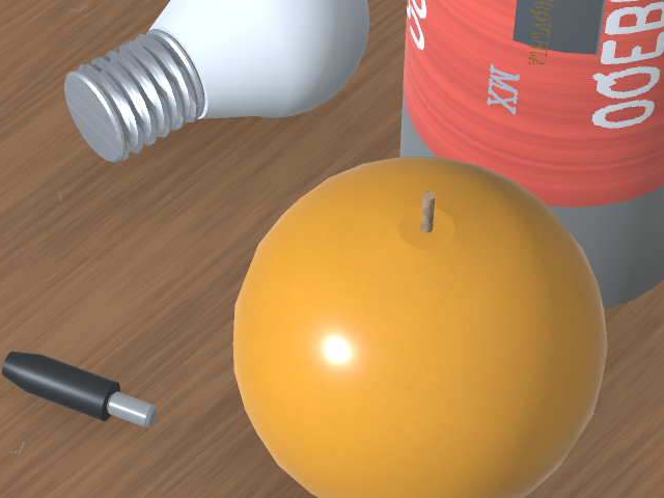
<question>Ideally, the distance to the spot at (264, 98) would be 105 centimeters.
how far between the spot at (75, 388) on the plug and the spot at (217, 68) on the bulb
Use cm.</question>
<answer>The distance is about 9 centimeters.</answer>
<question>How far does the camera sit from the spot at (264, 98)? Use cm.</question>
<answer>That's 56 centimeters.</answer>
